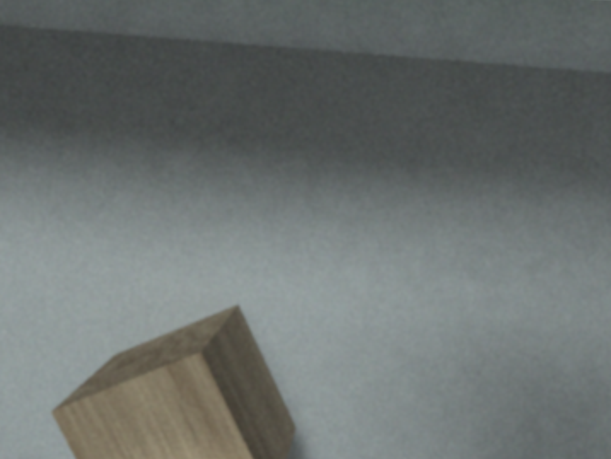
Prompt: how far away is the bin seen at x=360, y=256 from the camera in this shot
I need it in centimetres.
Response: about 14.5 centimeters

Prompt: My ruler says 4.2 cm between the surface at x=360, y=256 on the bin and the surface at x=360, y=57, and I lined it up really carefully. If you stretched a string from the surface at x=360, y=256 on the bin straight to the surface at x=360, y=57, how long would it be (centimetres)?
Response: 4.2 centimeters

